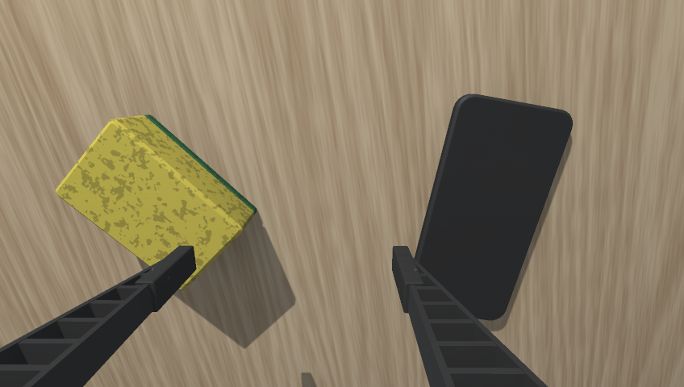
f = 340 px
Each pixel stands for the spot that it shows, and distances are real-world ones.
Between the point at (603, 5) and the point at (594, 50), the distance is 2.4 cm.
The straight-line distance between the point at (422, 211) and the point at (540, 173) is 7.6 cm.
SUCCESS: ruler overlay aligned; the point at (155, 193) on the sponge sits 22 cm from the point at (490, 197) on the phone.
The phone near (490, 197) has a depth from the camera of 23.9 cm.
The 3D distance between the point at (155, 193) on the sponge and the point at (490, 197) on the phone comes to 22 cm.
